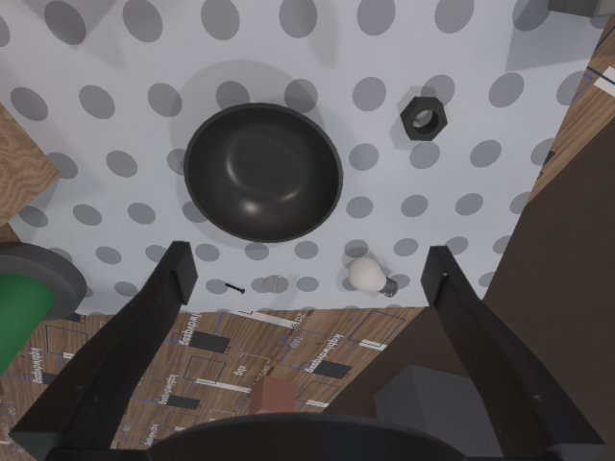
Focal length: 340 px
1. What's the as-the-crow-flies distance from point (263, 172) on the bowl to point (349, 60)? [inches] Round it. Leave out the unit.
4
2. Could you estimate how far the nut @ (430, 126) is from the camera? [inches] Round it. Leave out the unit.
9
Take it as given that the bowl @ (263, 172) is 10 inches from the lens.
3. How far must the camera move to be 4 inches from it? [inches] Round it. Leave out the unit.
6
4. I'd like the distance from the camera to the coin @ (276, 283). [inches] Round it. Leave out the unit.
13
